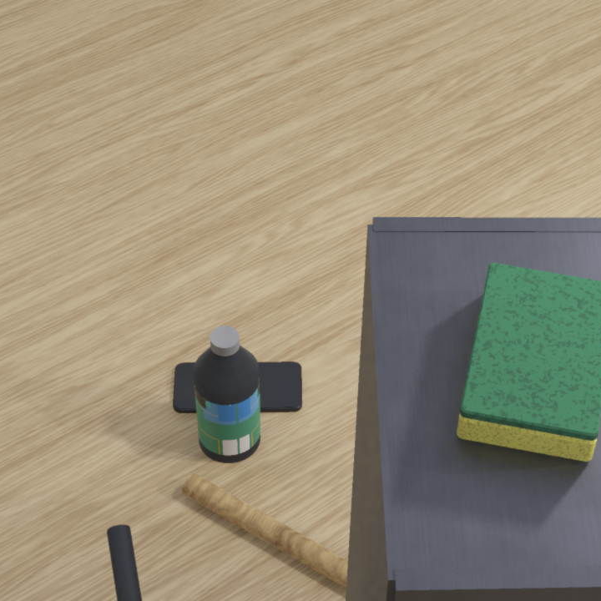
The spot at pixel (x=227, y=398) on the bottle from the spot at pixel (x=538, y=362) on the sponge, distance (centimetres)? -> 76.1
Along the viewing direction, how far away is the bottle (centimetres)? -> 147
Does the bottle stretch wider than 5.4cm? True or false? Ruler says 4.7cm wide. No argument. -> false
